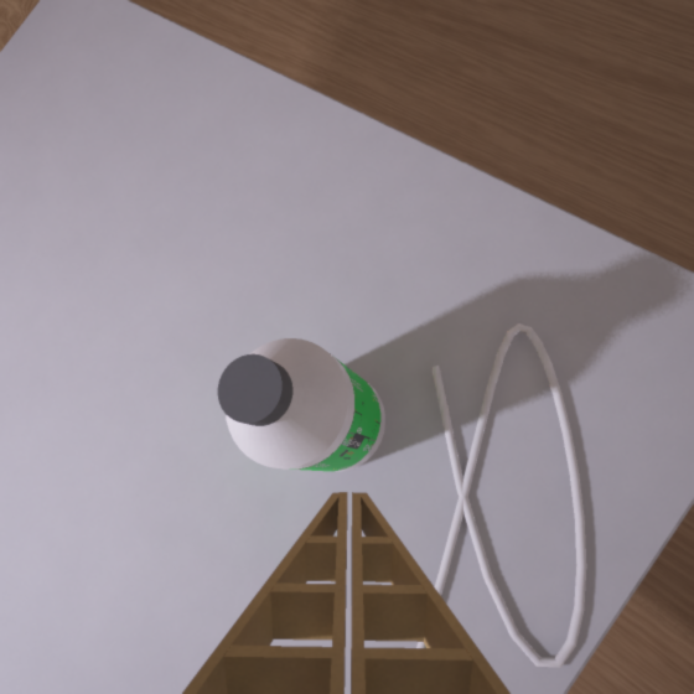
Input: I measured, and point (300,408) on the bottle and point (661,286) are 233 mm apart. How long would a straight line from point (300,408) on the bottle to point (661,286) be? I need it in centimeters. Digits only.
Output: 23.3
